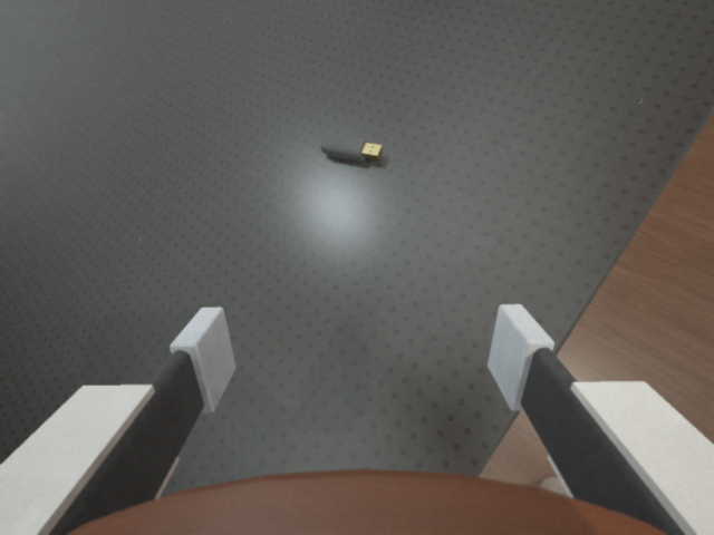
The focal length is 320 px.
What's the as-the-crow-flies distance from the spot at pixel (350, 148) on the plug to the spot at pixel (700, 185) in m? 1.28 m
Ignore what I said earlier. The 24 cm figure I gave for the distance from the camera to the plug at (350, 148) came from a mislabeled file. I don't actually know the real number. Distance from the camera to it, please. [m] 0.223 m
